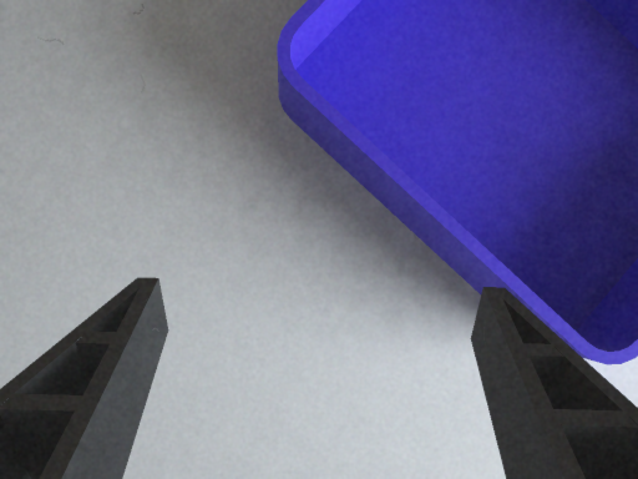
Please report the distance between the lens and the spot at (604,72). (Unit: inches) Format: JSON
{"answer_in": 8.6}
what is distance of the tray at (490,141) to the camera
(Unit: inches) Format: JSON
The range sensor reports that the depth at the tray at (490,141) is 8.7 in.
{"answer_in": 8.7}
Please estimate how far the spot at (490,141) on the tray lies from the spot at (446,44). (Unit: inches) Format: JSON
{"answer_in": 1.7}
